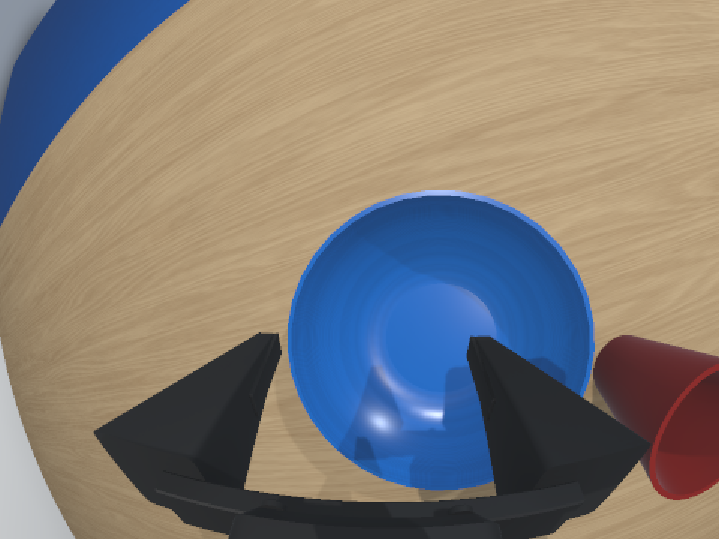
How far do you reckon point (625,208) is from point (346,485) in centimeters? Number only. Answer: 30.5
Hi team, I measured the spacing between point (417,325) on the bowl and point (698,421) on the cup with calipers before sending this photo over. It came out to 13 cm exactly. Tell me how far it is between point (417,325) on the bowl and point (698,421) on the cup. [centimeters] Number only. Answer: 13
